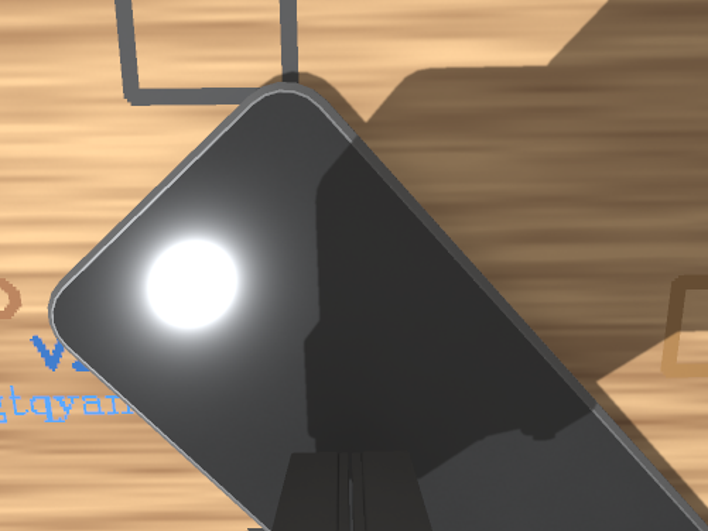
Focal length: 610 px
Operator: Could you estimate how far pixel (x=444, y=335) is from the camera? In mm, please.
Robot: 129mm
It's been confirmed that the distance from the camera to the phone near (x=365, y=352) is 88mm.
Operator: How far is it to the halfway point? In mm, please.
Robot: 44mm
